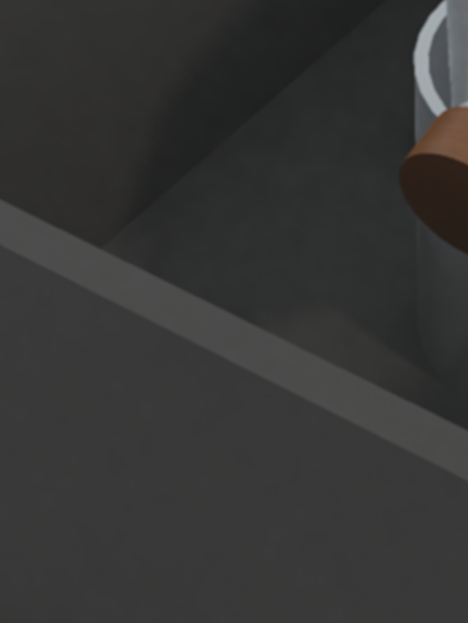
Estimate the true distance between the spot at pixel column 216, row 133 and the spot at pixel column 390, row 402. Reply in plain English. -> Just about 9.4 inches.
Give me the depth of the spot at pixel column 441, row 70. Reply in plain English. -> It's about 23.6 inches away.
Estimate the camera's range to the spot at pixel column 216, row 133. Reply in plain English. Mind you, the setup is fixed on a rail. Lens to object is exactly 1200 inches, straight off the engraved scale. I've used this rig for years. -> Roughly 26.7 inches. The 1200 inches figure must have the wrong number or unit.
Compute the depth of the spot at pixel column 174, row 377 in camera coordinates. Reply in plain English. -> It's 18.6 inches away.
